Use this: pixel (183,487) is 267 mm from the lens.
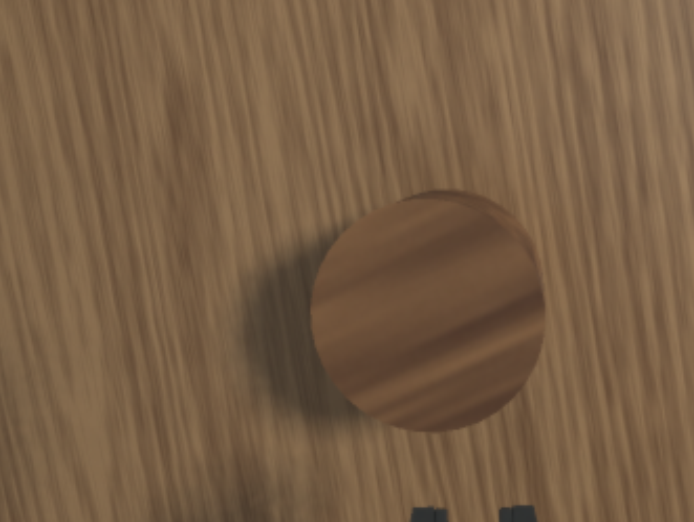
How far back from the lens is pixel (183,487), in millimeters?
The depth is 267 mm.
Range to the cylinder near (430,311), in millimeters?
Depth: 189 mm.
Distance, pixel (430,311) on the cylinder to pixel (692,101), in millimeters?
I get 103 mm.
